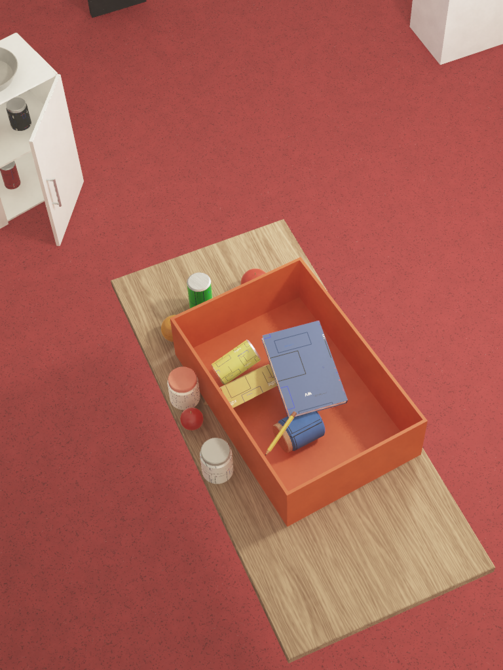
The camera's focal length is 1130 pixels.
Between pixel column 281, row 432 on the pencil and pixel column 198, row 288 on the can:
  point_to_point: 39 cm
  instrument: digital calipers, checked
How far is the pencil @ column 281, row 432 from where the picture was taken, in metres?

around 2.2 meters

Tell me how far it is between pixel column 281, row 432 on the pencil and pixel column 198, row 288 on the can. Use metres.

0.39 meters

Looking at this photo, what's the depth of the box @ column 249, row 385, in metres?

around 2.28 meters

